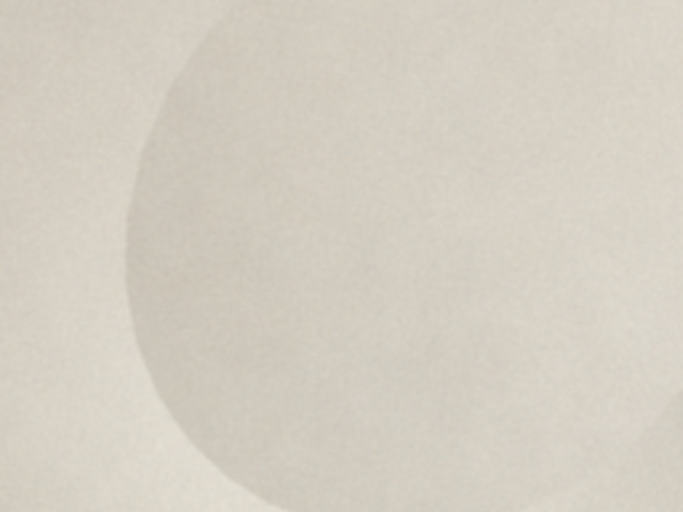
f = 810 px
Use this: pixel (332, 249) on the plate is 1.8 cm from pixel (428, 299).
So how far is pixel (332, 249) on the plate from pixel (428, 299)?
The Euclidean distance from pixel (332, 249) on the plate to pixel (428, 299) measures 1.8 cm.
